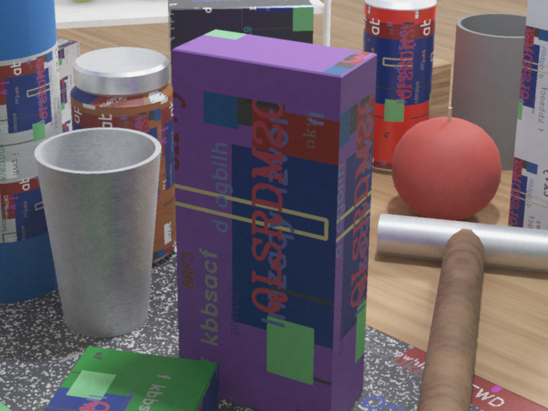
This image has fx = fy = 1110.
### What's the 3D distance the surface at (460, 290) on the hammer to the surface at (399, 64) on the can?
23.4 centimeters

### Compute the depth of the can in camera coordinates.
81.3 centimeters

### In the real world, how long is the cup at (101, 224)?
11.9 centimeters

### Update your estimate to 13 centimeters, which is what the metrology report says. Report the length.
13 centimeters

